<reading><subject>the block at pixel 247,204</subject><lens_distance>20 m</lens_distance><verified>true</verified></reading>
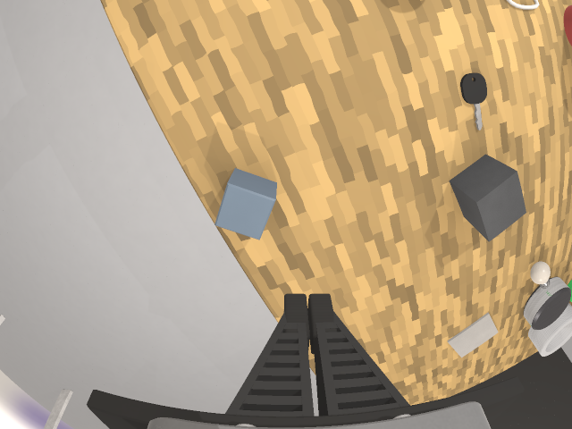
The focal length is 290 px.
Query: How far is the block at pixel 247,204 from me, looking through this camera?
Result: I think there's been a mix-up: it looks like 20.4 centimeters, not 20 m.
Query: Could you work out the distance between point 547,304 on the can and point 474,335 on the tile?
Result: 12.1 centimeters
